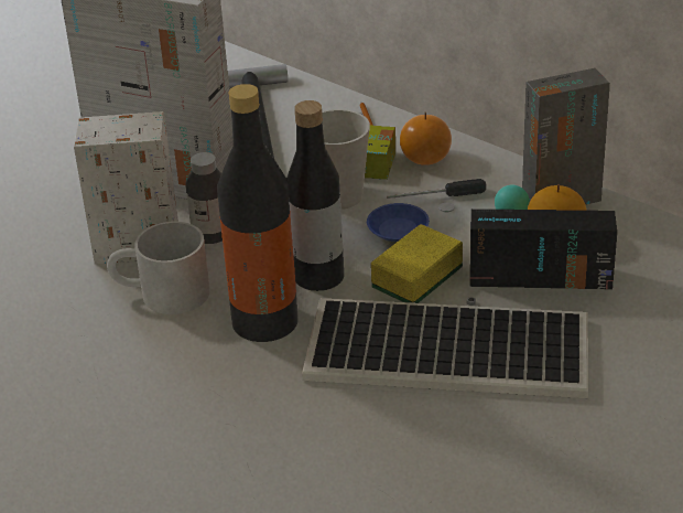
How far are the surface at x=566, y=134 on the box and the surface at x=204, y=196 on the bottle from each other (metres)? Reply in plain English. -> Roughly 0.44 m in a straight line.
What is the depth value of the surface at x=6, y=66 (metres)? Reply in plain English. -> Looks like 2.14 m.
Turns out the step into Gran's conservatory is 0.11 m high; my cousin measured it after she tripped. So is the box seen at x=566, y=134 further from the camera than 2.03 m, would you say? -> No
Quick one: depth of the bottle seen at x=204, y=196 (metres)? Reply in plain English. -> I'd say 1.71 m.
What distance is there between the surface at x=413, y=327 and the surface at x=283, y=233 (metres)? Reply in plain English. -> The distance is about 0.18 m.
